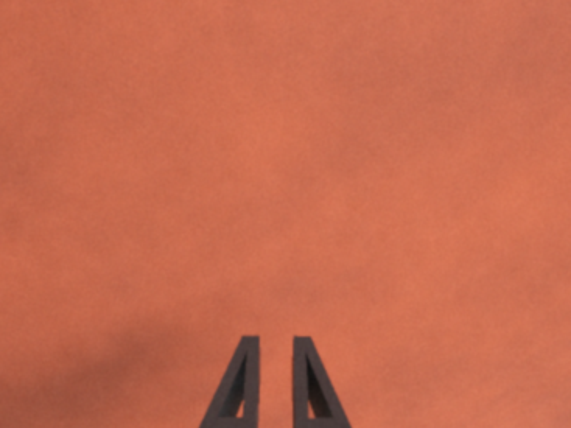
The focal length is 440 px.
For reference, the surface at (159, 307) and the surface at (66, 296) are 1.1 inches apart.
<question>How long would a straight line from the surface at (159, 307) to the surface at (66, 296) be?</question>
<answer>1.1 inches</answer>
